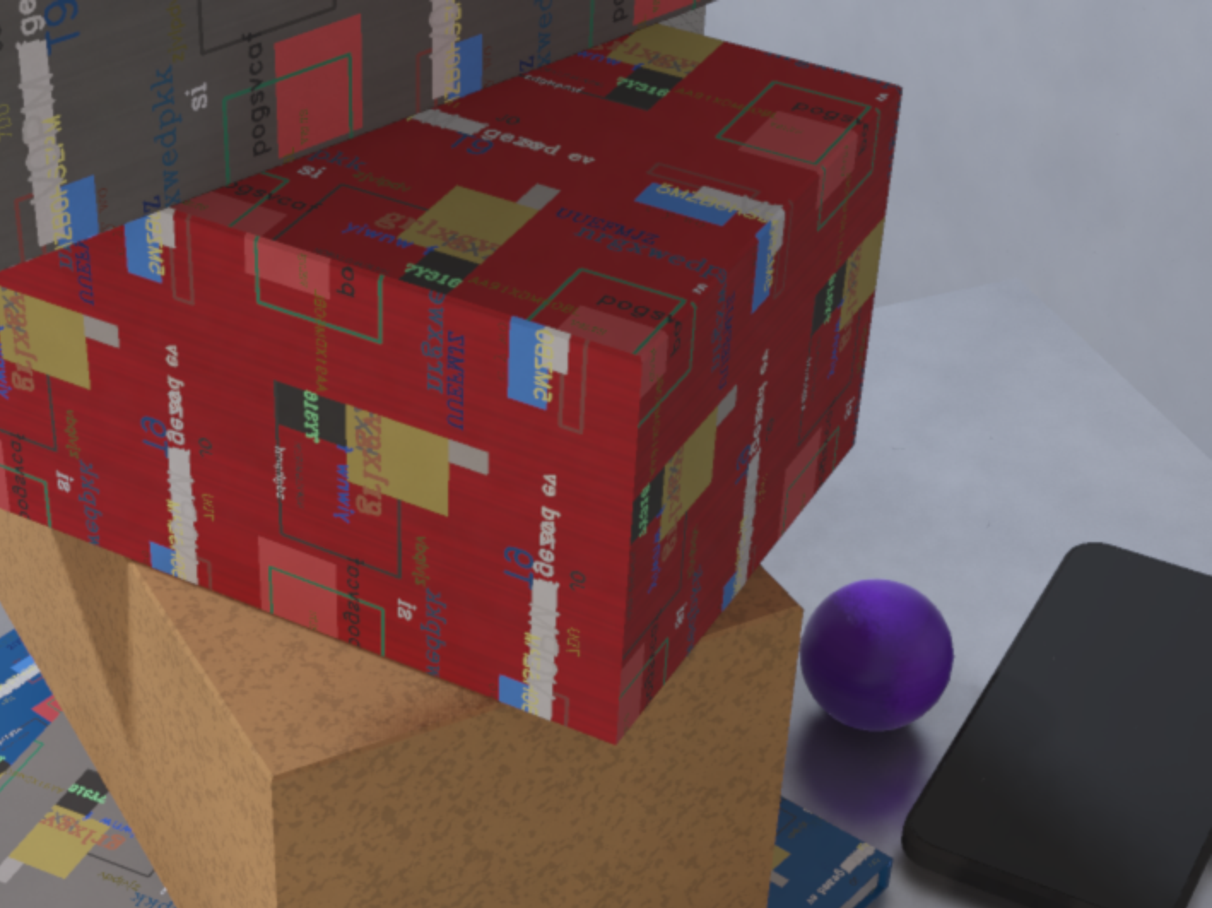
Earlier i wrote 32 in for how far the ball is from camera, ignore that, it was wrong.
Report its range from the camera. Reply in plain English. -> The camera is separated from the ball by 25.5 in.
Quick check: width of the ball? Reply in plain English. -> For the ball, the width is 1.5 in.
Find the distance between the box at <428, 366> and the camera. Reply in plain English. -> The scene depth at the box at <428, 366> is 18 in.
